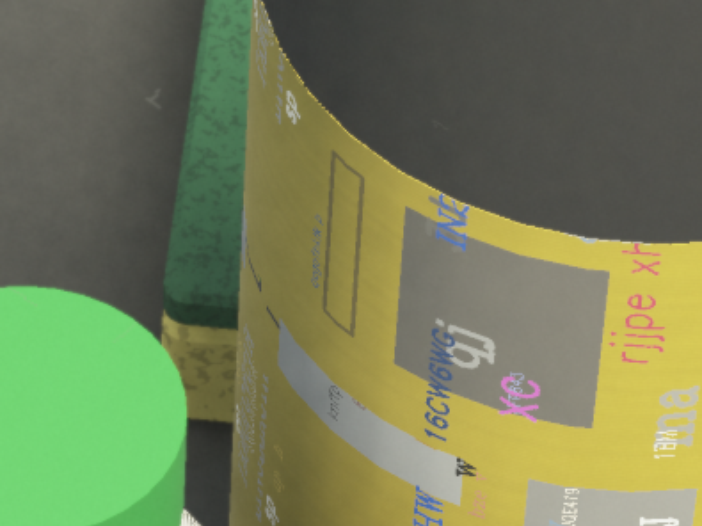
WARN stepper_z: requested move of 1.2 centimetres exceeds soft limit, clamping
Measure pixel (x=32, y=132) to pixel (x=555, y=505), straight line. Roughly 19.5 centimetres.
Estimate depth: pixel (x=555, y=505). Roughly 60.5 centimetres.
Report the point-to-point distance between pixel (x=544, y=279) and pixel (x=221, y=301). Roughly 15.9 centimetres.
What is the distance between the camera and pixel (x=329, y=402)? Roughly 61.3 centimetres.
